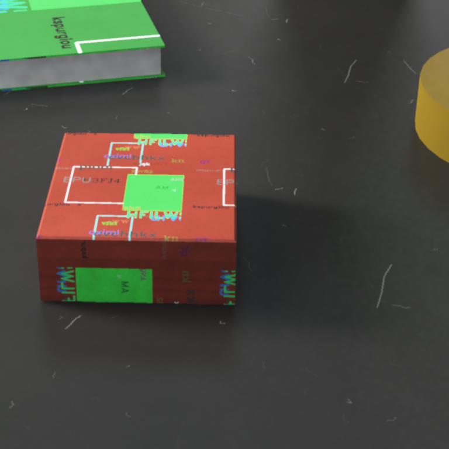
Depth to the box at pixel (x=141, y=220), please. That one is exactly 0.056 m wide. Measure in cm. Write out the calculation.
True size: about 5.6 cm (your figure)
Opposite edges: (42, 216), (235, 220)
Size in pixels = sqrt((235 - 42)^2 + (220 - 216)^2) = 193 px
Focal length: about 1190 px
Depth = focal length * true size / size in pixels = 1190 * 5.6 / 193 = 34.5 cm
